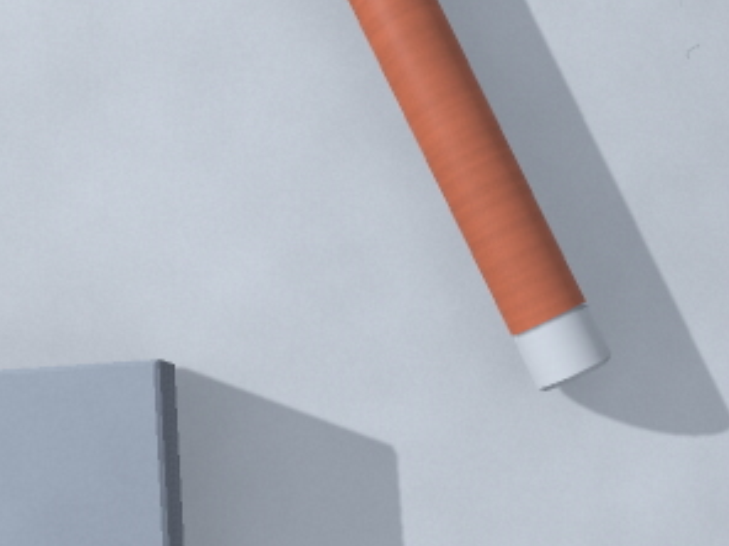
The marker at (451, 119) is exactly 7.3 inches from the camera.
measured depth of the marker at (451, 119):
7.3 inches.
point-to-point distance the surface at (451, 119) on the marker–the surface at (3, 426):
3.9 inches.
